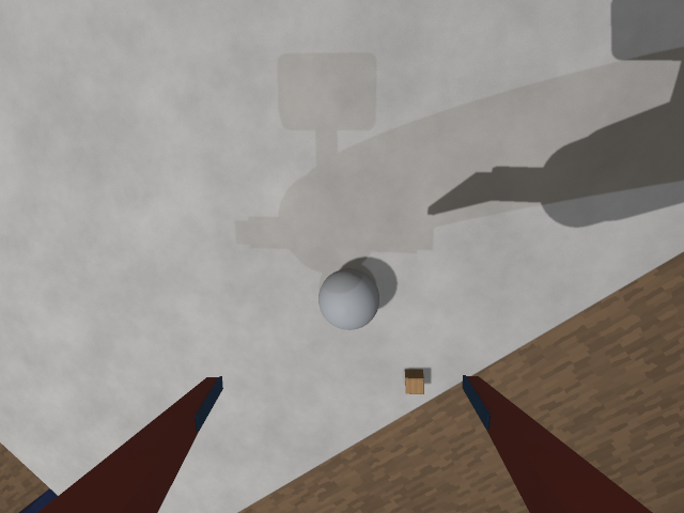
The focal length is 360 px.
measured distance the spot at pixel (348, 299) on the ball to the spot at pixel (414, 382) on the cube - 0.123 m
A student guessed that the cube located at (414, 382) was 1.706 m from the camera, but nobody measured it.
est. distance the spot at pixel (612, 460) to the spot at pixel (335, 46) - 1.356 m
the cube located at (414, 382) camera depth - 0.356 m
